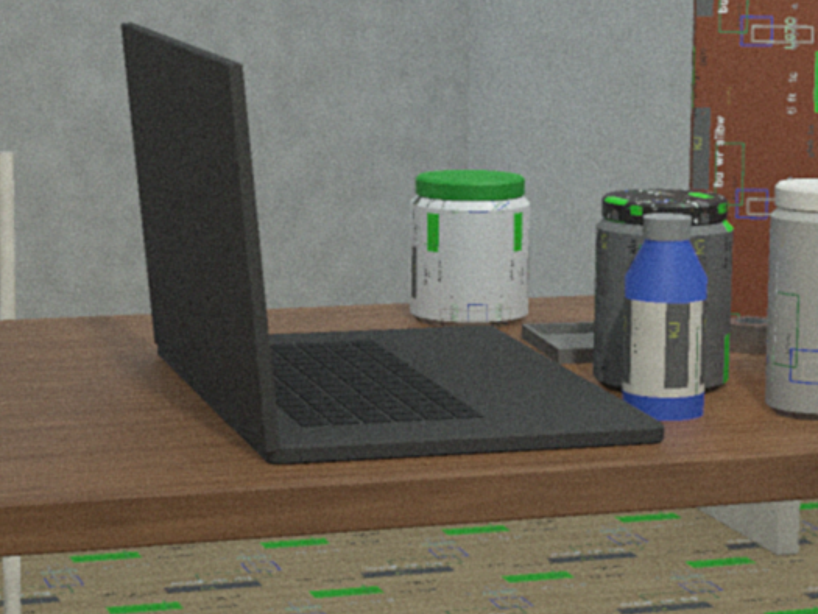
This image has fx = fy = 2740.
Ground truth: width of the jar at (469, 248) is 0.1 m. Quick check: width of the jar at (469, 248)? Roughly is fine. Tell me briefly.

The jar at (469, 248) has a width of 0.1 m.

